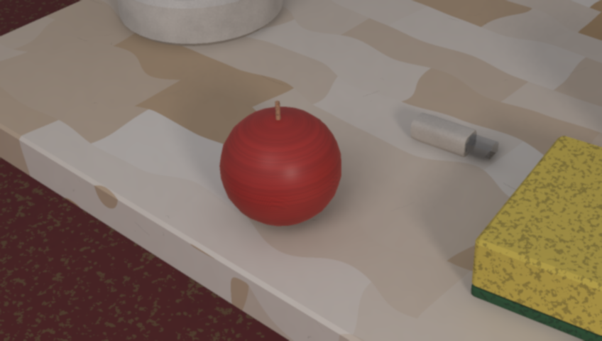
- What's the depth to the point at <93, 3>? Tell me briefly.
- In camera coordinates, the point at <93, 3> has a depth of 76.6 centimeters.
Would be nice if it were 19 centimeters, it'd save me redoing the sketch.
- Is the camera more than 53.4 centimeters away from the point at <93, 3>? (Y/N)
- Y.
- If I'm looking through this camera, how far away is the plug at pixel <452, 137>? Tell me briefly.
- The camera is separated from the plug at pixel <452, 137> by 58.2 centimeters.
